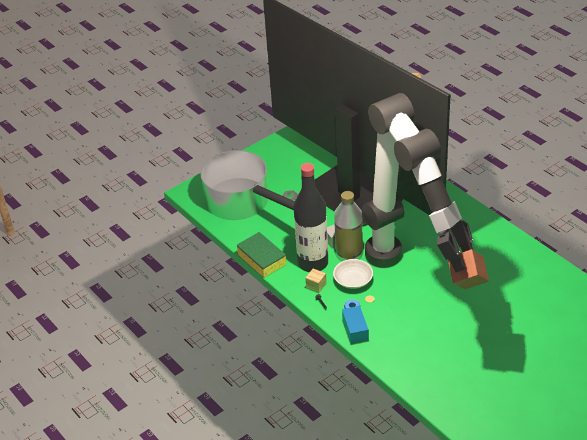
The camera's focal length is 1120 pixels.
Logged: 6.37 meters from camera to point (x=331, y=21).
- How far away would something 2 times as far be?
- 12.74 meters
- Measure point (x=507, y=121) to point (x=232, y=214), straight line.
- ~2.27 meters
